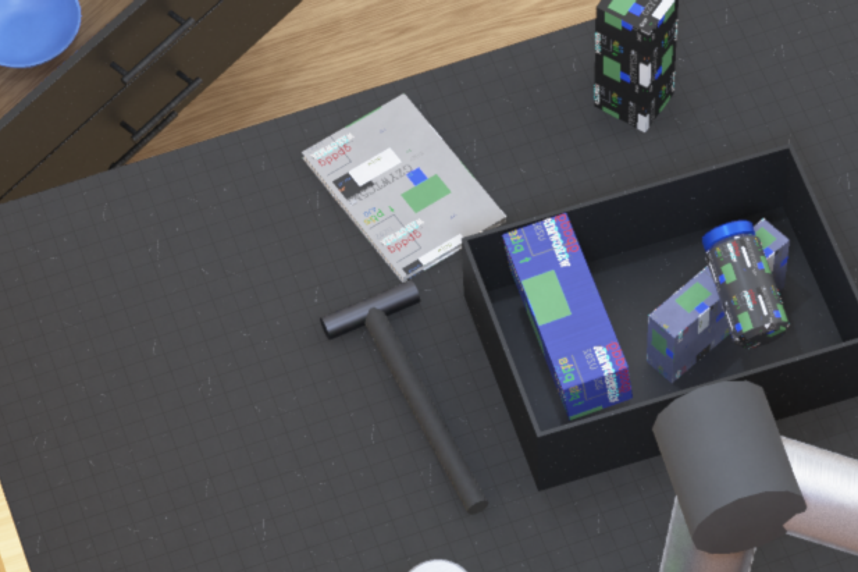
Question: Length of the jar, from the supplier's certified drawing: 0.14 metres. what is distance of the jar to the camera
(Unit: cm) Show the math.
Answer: Physical span ≈ 14.0 cm (as stated)
Edges: (724, 224), (765, 344)
Span in the image = √((765 − 724)² + (344 − 224)²) = 127 px
Focal length ≈ 3360 px
Distance from the camera = focal length × physical span ÷ span in the image = 3360 × 14.0 ÷ 127 = 370.4 cm
